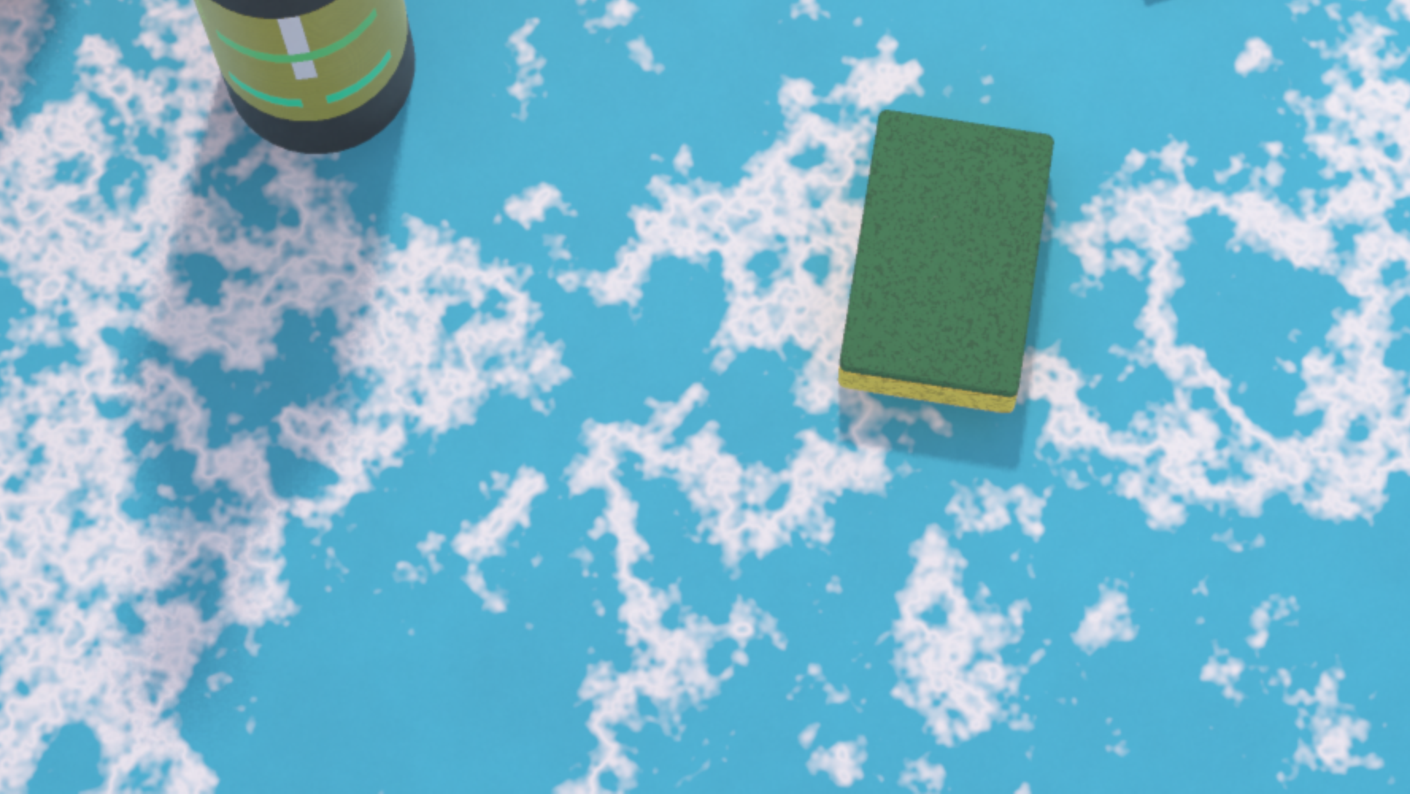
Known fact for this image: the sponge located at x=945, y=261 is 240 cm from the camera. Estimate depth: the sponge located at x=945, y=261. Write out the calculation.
Depth: about 240.0 cm (your figure)
No estimate is needed, so the answer is 240.0 cm.
